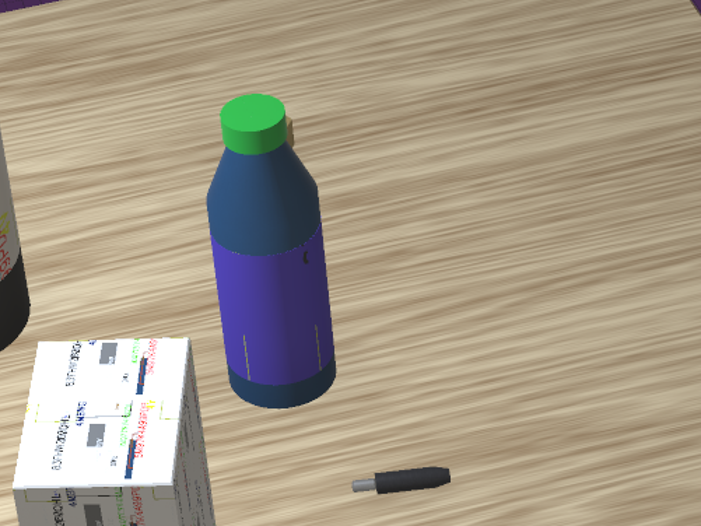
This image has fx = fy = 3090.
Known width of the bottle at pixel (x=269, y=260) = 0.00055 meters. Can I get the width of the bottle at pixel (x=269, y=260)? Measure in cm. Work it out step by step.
0.00055 meters can't be right, so I'll go by the picture.
Depth ≈ 144.3 cm
Endpoints: (213, 257), (322, 244)
Size in the image = √((322 − 213)² + (257 − 244)²) = 110 px
True size = depth × size in the image / focal length = 144.3 × 110 / 3090 = 5.1 cm
